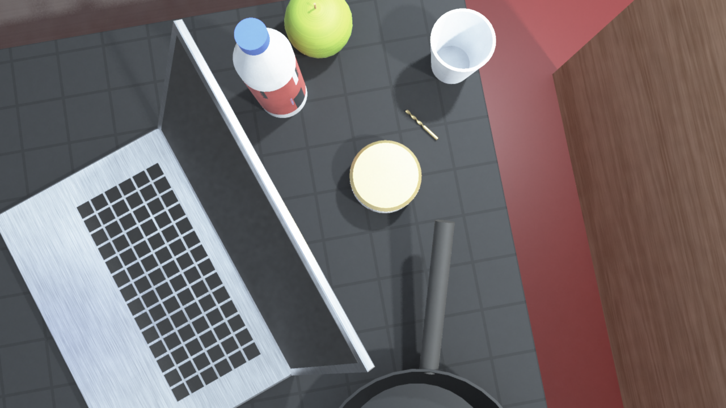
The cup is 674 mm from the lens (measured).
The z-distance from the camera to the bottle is 523 mm.
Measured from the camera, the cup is 674 mm away.
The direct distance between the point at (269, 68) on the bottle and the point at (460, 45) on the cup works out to 285 mm.
